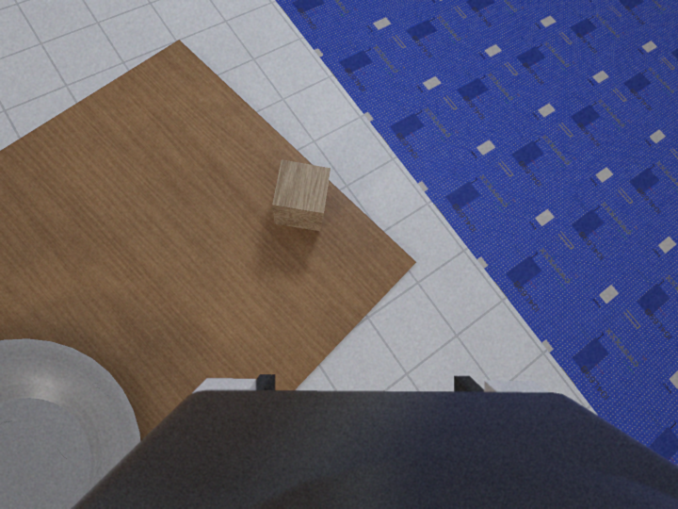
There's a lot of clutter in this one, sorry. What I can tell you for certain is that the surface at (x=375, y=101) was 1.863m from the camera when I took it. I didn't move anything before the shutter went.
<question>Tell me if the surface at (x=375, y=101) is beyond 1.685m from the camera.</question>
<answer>Yes</answer>
